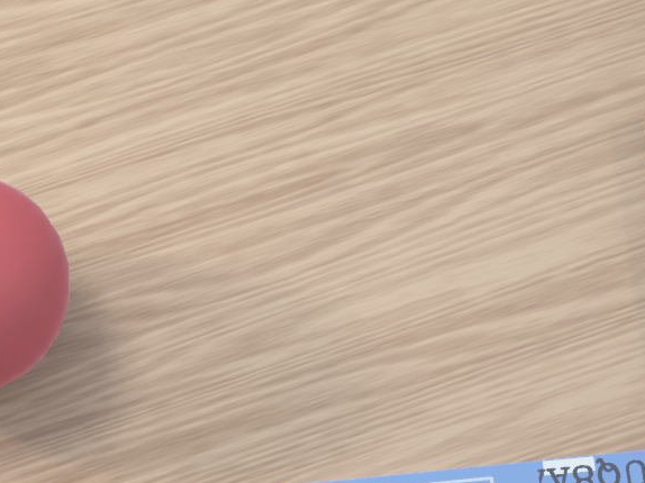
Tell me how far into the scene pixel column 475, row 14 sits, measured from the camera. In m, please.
1.75

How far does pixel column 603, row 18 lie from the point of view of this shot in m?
1.75

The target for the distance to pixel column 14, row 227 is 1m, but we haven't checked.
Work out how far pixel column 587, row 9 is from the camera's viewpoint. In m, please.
1.75

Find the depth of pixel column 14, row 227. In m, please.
1.62

